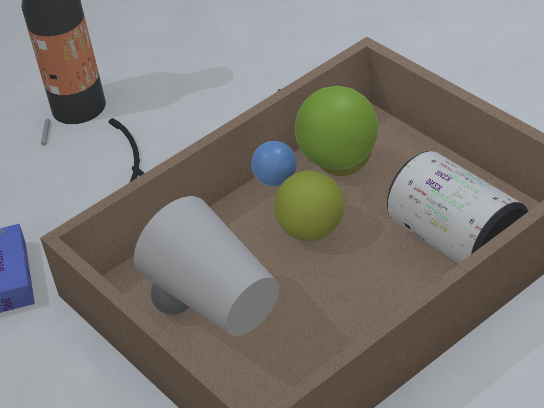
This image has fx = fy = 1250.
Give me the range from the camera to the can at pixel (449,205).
approximately 1.085 meters
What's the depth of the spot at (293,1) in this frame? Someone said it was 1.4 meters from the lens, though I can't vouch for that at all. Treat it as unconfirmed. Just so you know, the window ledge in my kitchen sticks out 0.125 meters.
approximately 1.471 meters
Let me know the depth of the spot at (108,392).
approximately 1.063 meters
